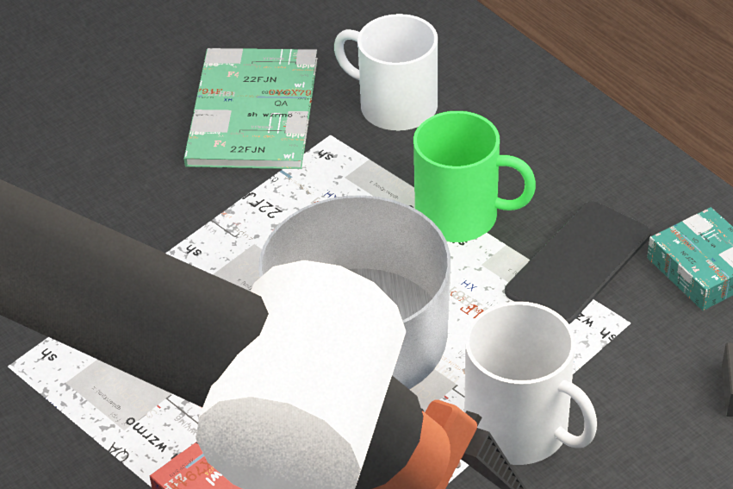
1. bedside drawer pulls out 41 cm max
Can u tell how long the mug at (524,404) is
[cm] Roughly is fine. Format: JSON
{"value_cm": 14}
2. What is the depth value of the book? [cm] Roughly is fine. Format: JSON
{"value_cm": 176}
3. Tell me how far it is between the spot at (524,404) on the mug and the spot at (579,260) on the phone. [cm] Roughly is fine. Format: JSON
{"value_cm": 25}
